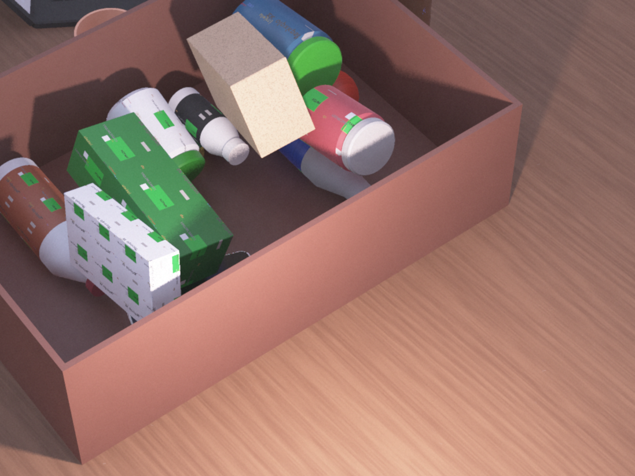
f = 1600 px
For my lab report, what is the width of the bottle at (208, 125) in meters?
Approx. 0.04 meters
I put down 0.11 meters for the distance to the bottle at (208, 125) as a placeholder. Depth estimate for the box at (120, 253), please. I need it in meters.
Approx. 1.68 meters
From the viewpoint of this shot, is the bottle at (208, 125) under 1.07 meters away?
Nope
